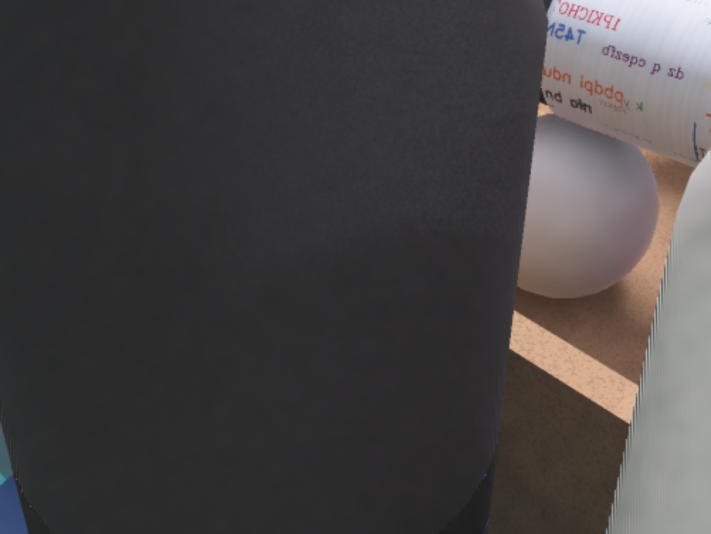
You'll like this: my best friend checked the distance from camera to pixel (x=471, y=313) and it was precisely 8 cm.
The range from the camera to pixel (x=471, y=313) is 8 cm.
